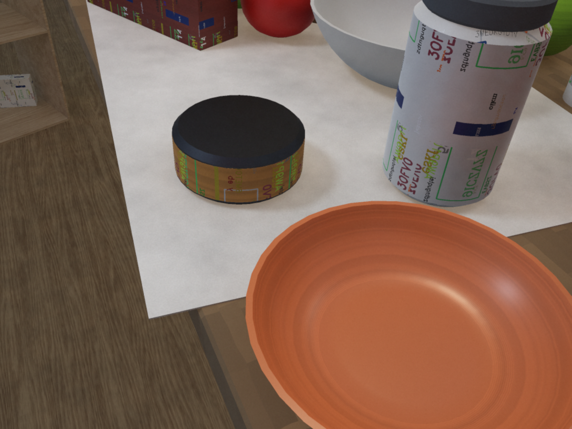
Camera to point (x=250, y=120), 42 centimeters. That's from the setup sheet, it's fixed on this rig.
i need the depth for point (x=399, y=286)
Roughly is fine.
The camera is 34 centimeters from point (x=399, y=286).
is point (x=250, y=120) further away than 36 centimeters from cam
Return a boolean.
true
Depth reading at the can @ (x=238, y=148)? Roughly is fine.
That's 39 centimeters.
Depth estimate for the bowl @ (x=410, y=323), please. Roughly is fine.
The depth is 32 centimeters.
